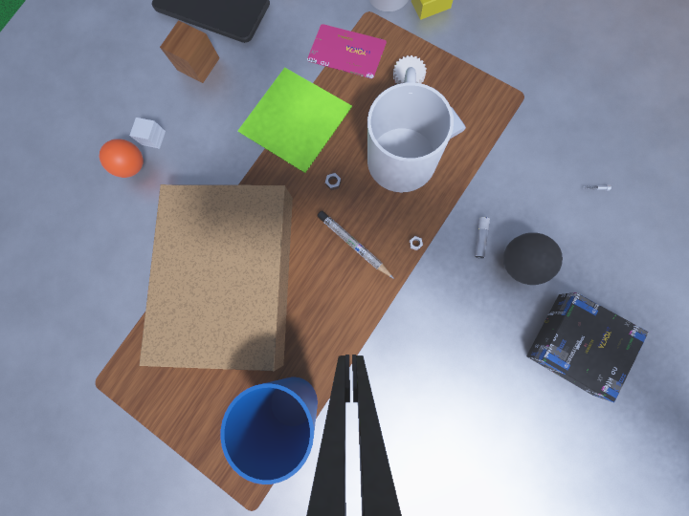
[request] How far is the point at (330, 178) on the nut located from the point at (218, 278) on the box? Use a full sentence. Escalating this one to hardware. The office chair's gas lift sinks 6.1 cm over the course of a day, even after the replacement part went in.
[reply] From the point at (330, 178) on the nut to the point at (218, 278) on the box it is 16.5 cm.
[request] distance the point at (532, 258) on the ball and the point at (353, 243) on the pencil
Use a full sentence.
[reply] Measured in 3D, the distance from the point at (532, 258) on the ball to the point at (353, 243) on the pencil is 17.6 cm.
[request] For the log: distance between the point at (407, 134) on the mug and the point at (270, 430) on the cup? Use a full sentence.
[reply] Going straight from the point at (407, 134) on the mug to the point at (270, 430) on the cup covers 34.8 cm.
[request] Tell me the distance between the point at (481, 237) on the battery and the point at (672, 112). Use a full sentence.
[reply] As the crow flies, the point at (481, 237) on the battery to the point at (672, 112) is 26.5 cm.
